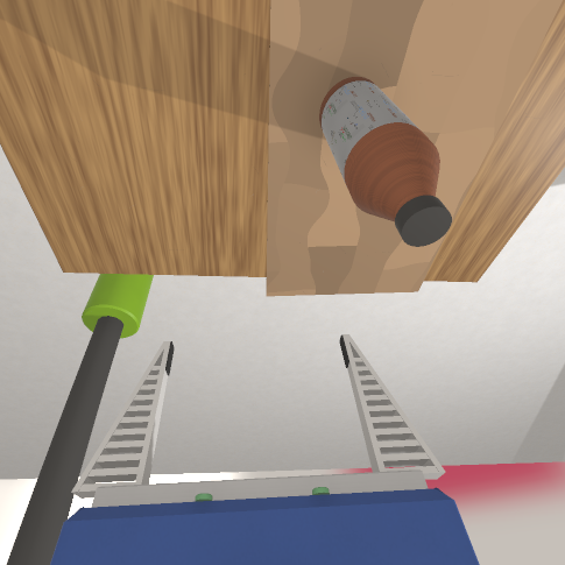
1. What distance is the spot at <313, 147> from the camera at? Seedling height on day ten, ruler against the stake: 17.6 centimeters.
37.4 centimeters.
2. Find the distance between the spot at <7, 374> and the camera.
Somewhere near 216.2 centimeters.
